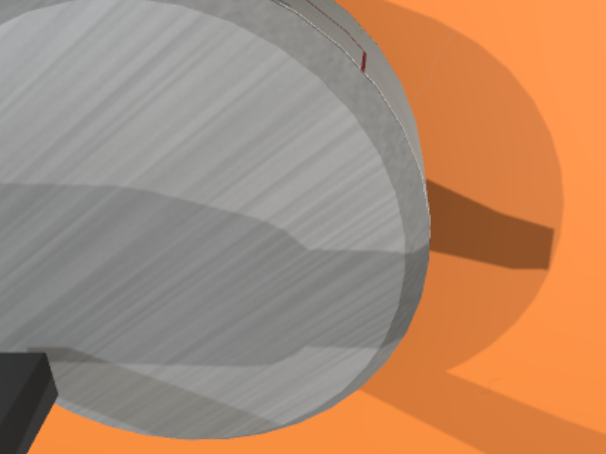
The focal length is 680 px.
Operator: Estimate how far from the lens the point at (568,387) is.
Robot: Measured from the camera, the point at (568,387) is 154 mm away.
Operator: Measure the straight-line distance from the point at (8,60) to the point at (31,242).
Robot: In the real scene, the point at (8,60) and the point at (31,242) are separated by 28 mm, point to point.
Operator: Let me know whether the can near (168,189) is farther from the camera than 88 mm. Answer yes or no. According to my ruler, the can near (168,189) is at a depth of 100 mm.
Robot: Yes.
